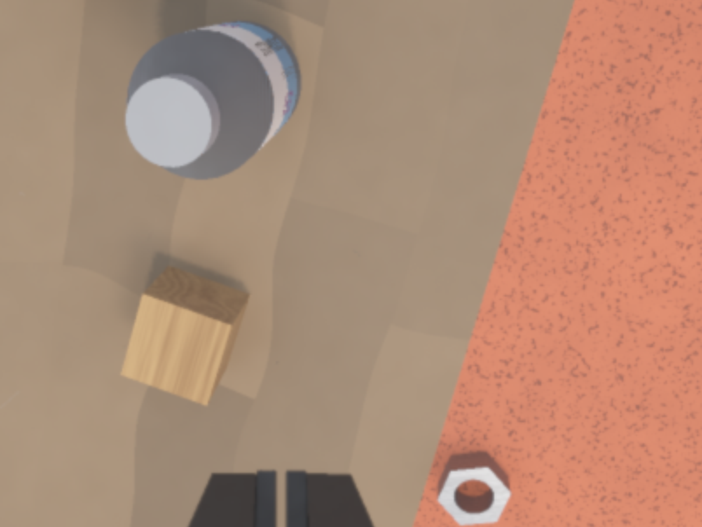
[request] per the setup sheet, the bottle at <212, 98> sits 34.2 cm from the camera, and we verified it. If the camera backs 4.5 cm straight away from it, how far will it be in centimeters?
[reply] 38.7 cm
